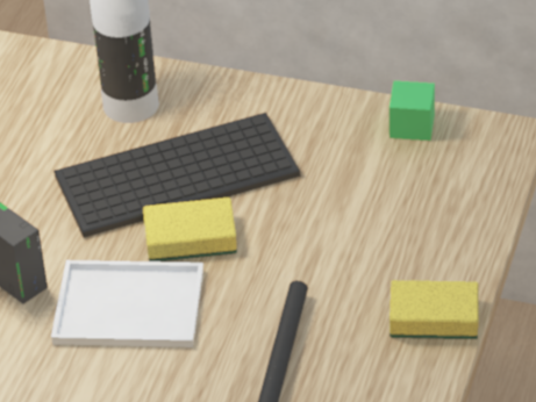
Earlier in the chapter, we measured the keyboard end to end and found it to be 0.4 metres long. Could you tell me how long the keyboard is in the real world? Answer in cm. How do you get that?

True size = 40.0 cm, as given
There's nothing to calculate: the length is 40.0 cm.
